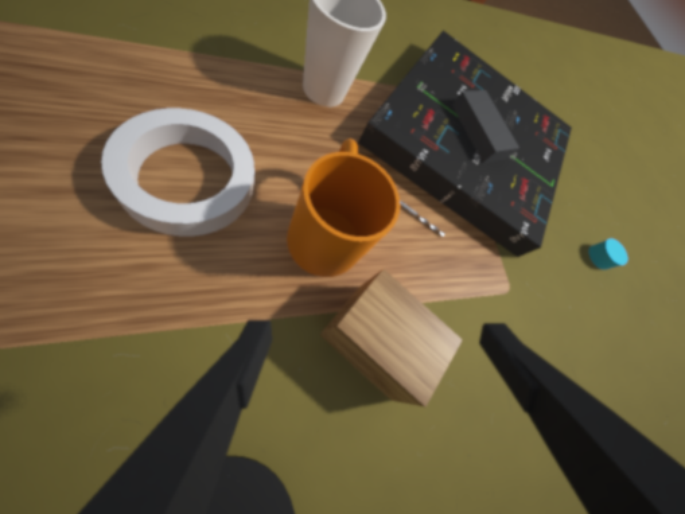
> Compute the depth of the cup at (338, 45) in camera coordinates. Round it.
I'd say 27 cm.
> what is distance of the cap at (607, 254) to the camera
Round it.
The camera is 37 cm from the cap at (607, 254).
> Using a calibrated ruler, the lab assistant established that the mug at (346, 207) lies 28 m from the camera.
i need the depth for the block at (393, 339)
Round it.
Roughly 21 cm from the viewpoint.
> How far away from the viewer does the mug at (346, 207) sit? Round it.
About 28 cm, going by the photo. Is 28 m a typo?
